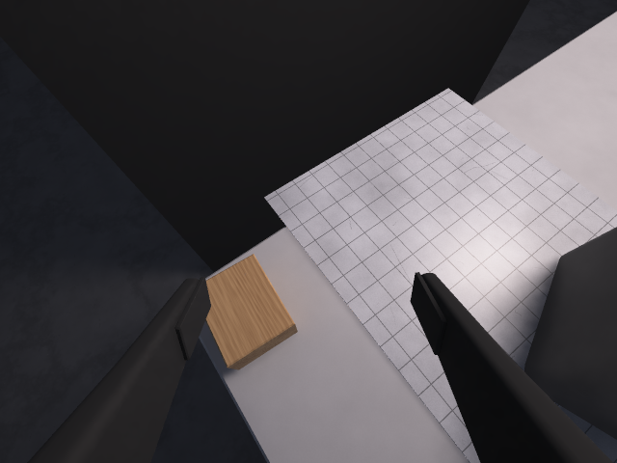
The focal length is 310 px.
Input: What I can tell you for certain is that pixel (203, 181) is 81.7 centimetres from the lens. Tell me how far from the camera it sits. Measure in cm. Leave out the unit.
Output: 81.7
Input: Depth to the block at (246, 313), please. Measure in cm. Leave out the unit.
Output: 28
